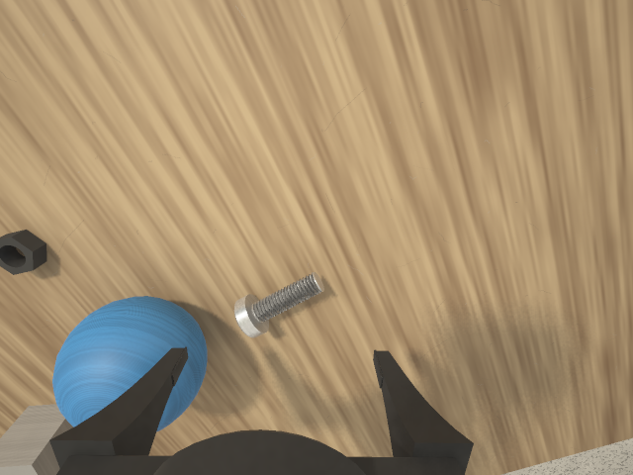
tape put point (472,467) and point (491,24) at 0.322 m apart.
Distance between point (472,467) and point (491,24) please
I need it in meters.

0.322 m

